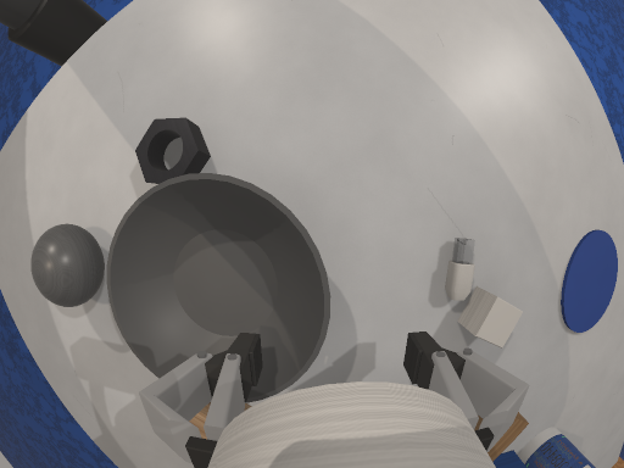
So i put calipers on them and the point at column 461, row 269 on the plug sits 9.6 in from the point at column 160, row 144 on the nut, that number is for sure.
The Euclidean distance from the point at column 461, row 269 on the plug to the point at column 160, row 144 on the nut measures 9.6 in.
